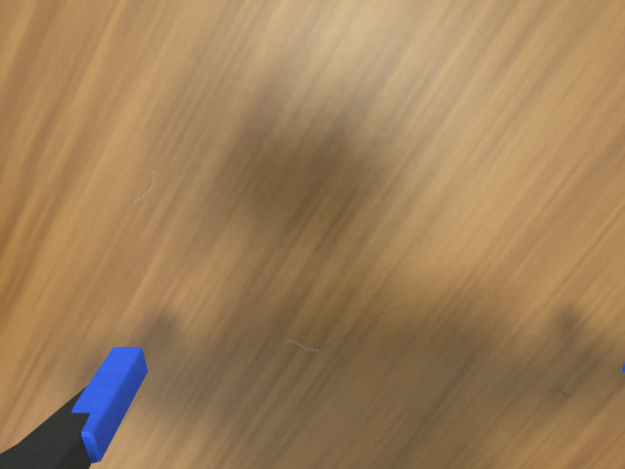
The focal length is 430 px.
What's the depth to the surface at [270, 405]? Somewhere near 12.4 cm.
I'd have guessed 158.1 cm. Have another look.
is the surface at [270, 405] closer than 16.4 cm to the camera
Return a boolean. True
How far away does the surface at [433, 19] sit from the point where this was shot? 10 cm or so.
